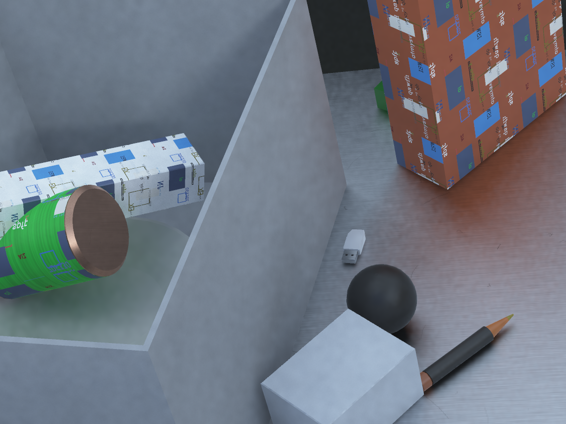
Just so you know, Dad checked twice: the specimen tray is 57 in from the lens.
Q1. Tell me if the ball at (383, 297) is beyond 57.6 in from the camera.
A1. No.

